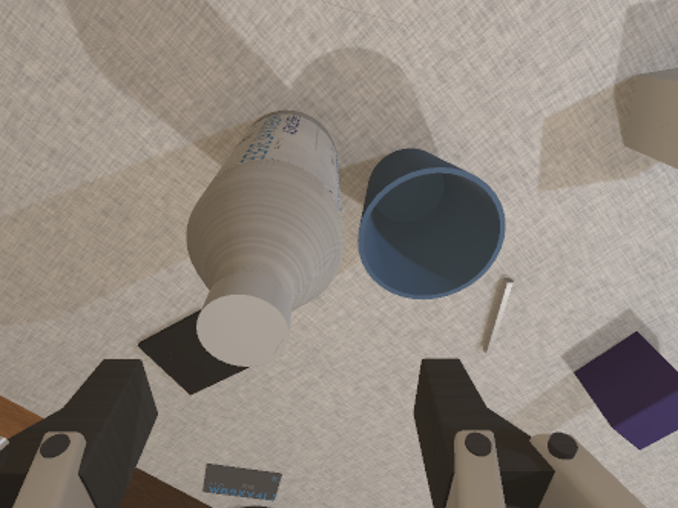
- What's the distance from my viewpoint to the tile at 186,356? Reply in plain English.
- Somewhere near 38.7 cm.
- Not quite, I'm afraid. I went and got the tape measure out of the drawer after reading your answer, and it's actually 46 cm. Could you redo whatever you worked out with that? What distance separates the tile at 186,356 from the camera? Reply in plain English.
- The camera is 46 cm from the tile at 186,356.
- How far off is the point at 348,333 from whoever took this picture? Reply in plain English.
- 45.8 cm from the camera.
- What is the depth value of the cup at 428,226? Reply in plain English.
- Depth: 37.7 cm.
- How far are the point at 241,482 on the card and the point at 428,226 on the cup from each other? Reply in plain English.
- It comes to 44.9 cm.
